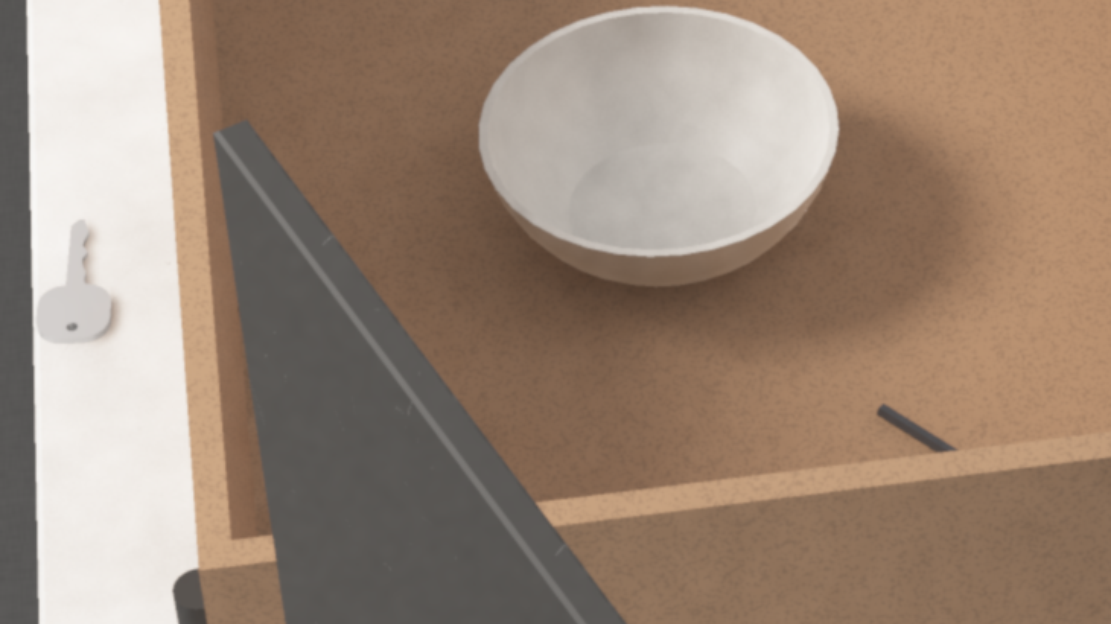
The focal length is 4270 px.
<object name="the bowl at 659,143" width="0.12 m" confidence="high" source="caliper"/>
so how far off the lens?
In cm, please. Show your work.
True size: about 12.0 cm (given)
Endpoints: (480, 146), (834, 146)
Size in pixels = 834 - 480 = 354 px
Depth = focal length * true size / size in pixels = 4270 * 12.0 / 354 = 144.7 cm
